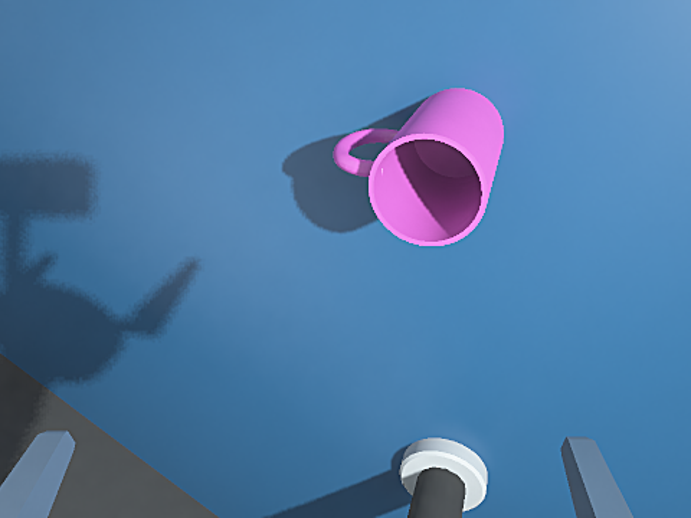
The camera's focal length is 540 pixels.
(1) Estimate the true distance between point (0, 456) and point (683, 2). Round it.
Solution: 81 cm
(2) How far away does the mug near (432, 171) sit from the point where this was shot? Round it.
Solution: 40 cm
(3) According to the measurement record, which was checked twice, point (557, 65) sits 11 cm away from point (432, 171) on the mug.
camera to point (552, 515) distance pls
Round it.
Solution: 54 cm
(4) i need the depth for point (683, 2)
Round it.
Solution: 31 cm
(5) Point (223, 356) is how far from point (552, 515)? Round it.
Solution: 38 cm
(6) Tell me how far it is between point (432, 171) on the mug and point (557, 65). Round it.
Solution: 11 cm
